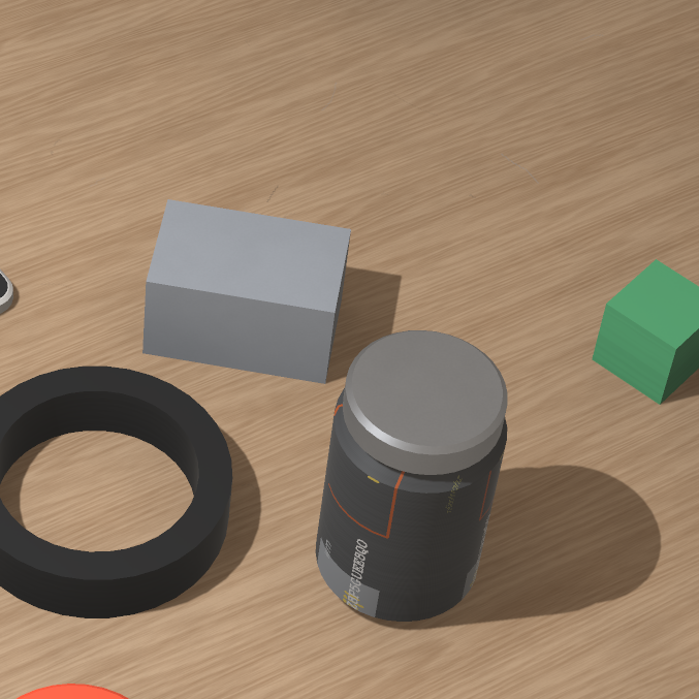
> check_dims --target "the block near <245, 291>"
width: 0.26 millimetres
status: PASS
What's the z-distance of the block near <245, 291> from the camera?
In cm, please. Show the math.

0.26 millimetres can't be right, so I'll go by the picture.
Actual span ~ 7.5 cm
Endpoints: (148, 274), (340, 307)
Span in pixels = sqrt((340 - 148)**2 + (307 - 274)**2) = 195 px
Focal length ~ 2500 px
Distance = focal length * actual span / span in pixels = 2500 * 7.5 / 195 = 96.2 cm
